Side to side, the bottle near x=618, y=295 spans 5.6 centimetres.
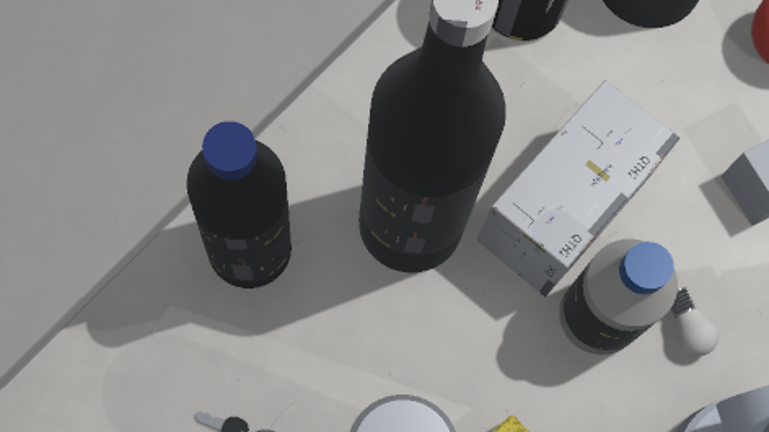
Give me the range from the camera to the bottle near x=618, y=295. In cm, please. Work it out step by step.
Real size ≈ 5.6 cm, as given
Opposite edges: (588, 264), (650, 327)
Size in the image = √((650 - 588)² + (327 - 264)²) = 88 px
Focal length ≈ 1080 px
Depth = focal length × real size / size in the image = 1080 × 5.6 / 88 = 68.7 cm
